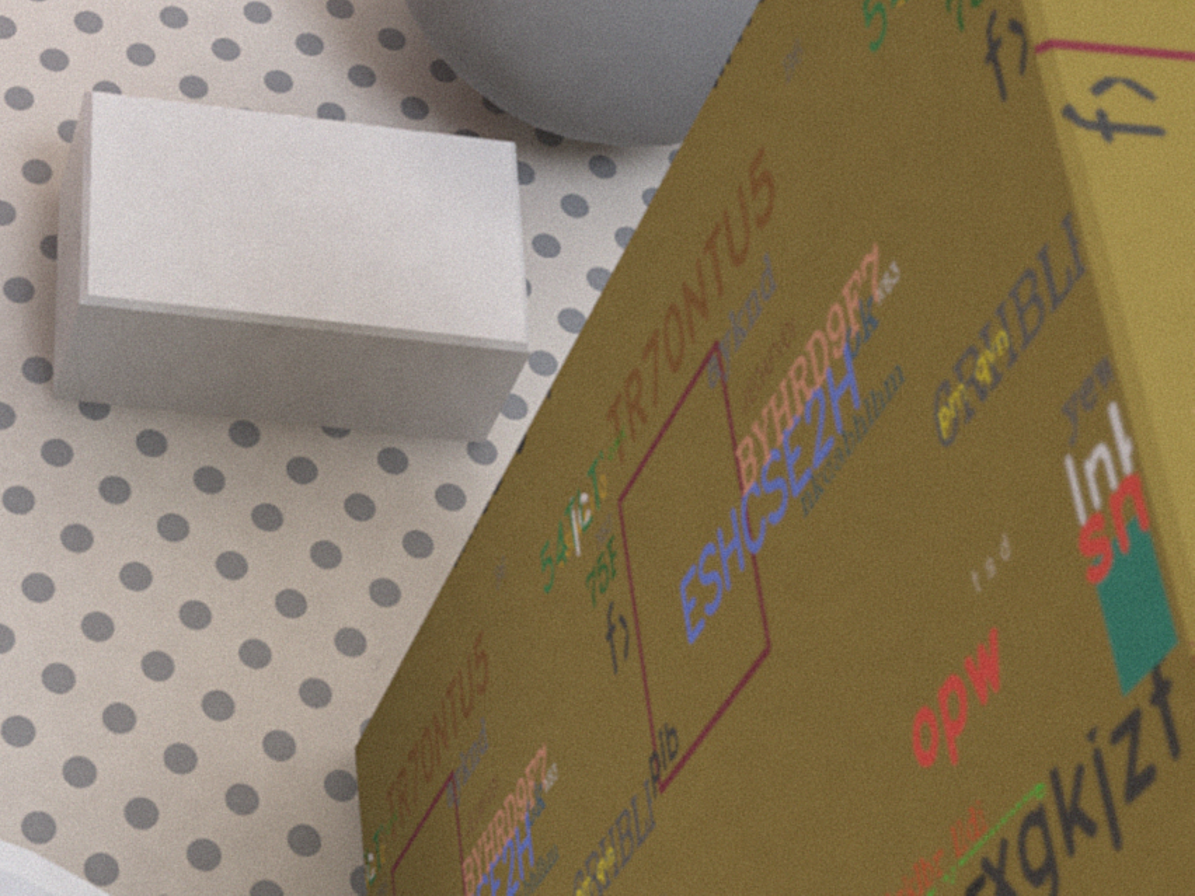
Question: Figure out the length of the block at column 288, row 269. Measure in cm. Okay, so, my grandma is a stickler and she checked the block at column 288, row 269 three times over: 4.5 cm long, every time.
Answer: 4.5 cm.

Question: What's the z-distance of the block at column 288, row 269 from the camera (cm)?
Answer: The camera is 27.6 cm from the block at column 288, row 269.

